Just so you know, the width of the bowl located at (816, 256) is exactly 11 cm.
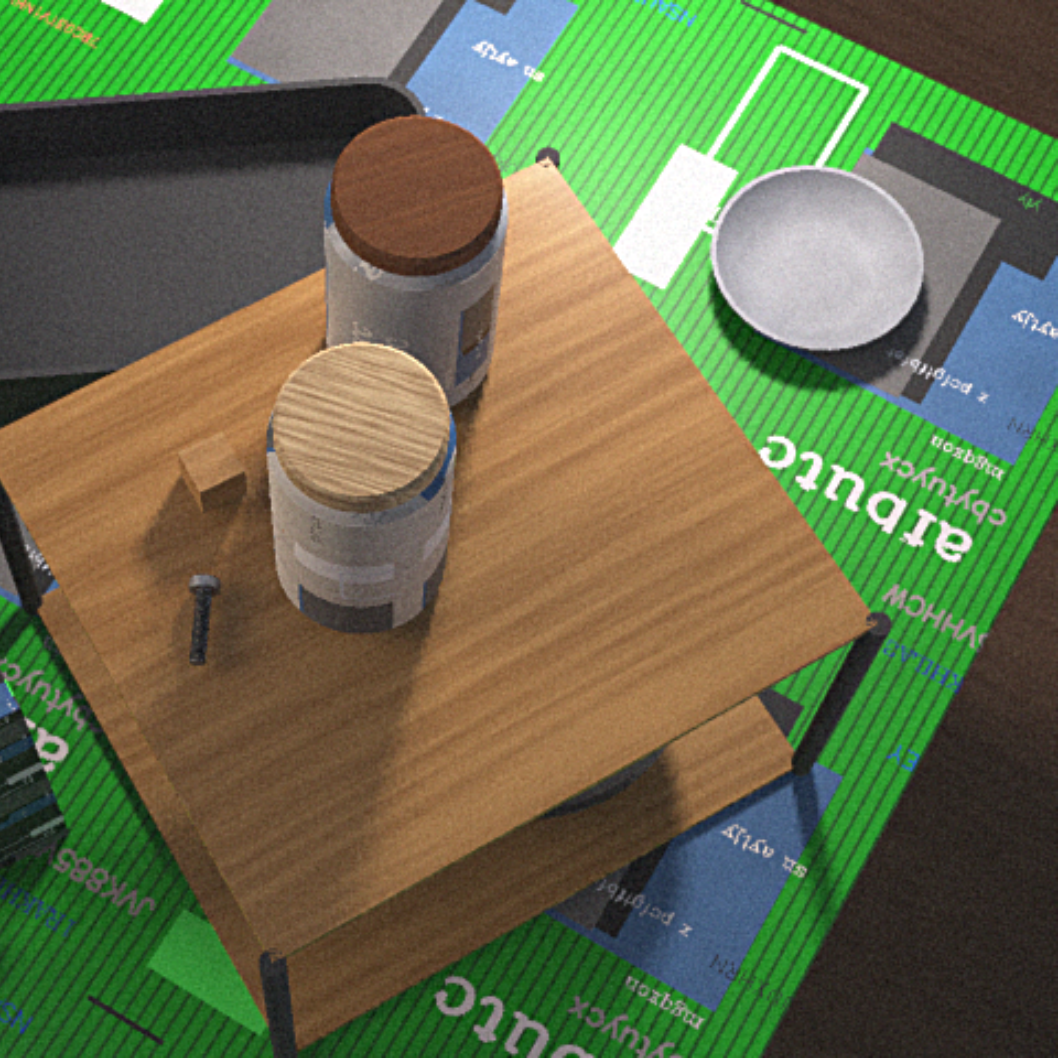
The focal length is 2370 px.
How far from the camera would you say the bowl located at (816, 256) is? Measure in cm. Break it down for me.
Actual size = 11.0 cm (your figure)
Endpoints: (713, 257), (922, 257)
Size in pixels = 922 − 713 = 209 px
Distance from the camera = focal length × actual size / size in pixels = 2370 × 11.0 / 209 = 124.7 cm
